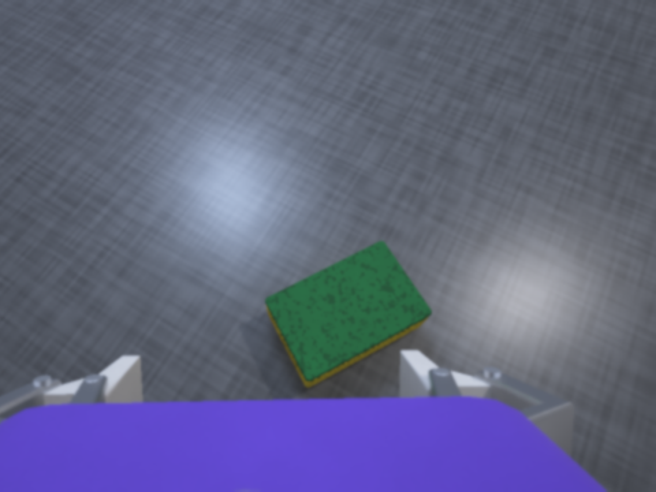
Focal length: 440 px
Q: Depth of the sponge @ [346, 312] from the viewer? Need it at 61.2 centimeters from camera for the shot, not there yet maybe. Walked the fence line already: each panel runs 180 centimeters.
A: 31.1 centimeters
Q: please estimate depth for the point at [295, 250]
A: 36.6 centimeters
